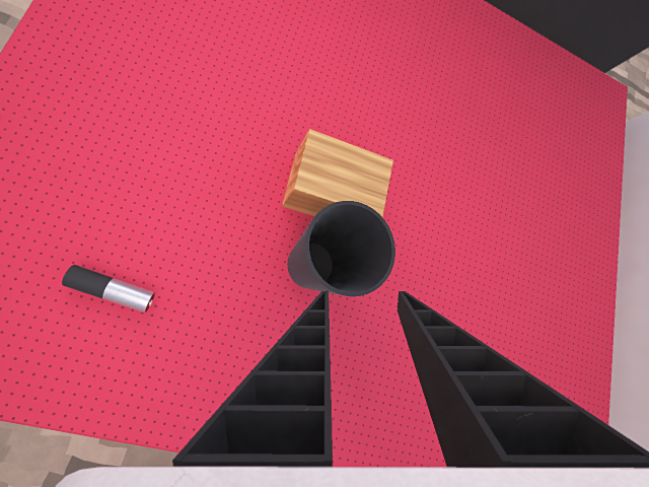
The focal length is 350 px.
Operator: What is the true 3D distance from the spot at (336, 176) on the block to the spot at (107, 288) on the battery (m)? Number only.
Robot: 0.211
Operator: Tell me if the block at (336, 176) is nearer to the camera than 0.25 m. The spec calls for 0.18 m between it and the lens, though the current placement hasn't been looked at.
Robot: no
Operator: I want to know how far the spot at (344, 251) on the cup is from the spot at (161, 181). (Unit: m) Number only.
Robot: 0.181
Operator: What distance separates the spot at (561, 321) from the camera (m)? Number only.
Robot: 0.443
